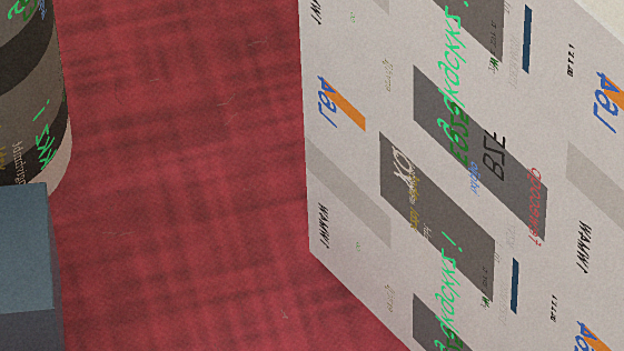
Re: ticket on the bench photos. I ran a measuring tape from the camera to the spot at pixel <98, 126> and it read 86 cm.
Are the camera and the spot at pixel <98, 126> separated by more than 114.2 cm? Nope
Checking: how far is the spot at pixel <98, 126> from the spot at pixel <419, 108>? 15.8 cm
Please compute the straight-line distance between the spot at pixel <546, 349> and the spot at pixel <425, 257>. 4.5 cm
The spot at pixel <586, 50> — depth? 64.3 cm
